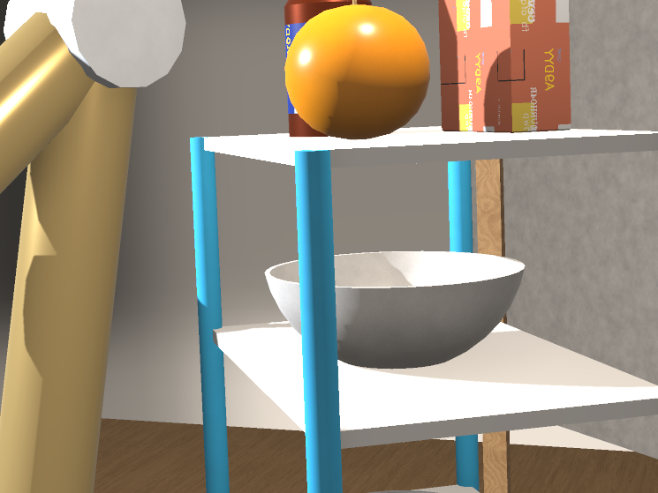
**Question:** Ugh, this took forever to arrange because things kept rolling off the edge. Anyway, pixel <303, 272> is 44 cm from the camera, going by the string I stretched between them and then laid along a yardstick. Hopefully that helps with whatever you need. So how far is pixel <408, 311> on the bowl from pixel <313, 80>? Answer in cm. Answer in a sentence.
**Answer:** I get 10.4 cm.

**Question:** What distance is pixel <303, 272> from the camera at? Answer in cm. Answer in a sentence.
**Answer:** It's 44 cm.

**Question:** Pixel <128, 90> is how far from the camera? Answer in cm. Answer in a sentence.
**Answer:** The camera is 77.4 cm from pixel <128, 90>.

